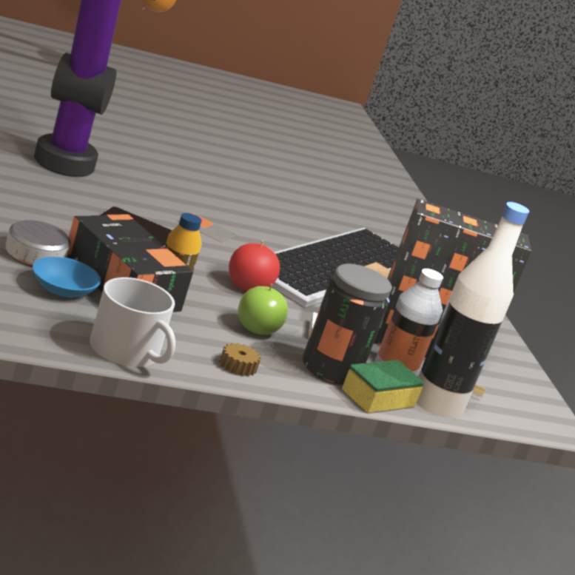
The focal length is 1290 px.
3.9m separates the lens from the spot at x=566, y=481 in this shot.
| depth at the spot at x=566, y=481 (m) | 3.9 |
